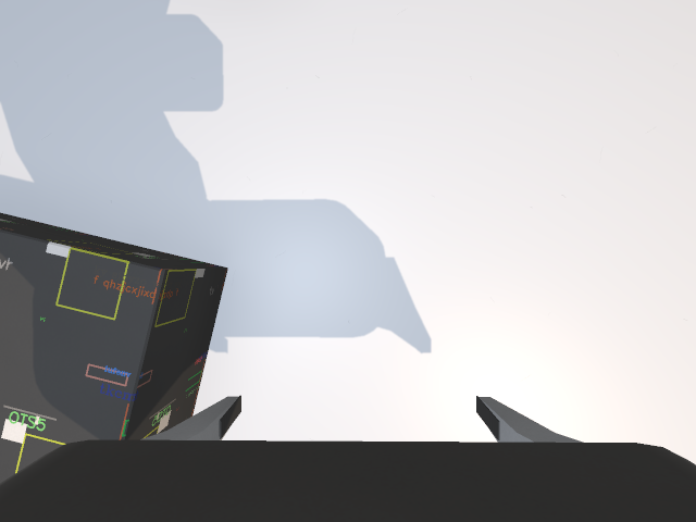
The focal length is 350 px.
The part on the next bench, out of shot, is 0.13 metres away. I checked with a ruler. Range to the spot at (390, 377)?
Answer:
0.2 metres
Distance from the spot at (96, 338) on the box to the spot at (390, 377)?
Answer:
0.142 metres
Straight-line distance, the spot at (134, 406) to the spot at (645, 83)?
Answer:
0.301 metres
